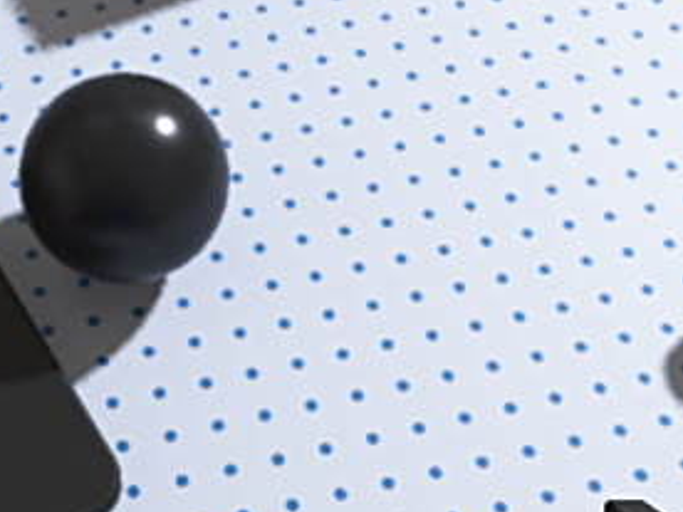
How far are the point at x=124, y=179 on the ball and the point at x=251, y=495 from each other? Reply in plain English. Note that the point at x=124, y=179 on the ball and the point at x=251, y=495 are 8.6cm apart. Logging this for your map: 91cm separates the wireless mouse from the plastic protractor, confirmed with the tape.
Straight-line distance, the point at x=124, y=179 on the ball to the point at x=251, y=495: 8.6cm.

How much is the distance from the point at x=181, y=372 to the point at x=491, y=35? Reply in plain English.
The direct distance between the point at x=181, y=372 and the point at x=491, y=35 works out to 15.6cm.

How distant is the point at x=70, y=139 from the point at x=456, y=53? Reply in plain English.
The point at x=456, y=53 and the point at x=70, y=139 are 14.8cm apart.

